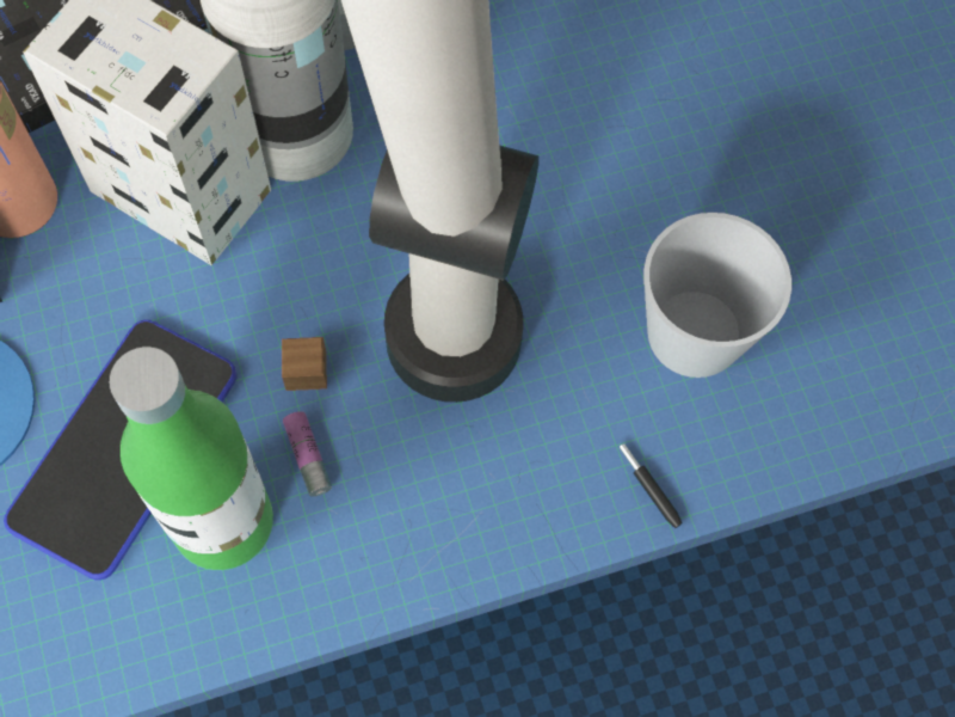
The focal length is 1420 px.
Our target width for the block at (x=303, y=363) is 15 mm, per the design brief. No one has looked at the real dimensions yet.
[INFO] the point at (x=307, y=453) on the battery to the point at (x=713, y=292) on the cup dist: 271 mm
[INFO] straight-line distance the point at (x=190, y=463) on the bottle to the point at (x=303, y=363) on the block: 180 mm
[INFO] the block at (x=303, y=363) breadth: 26 mm
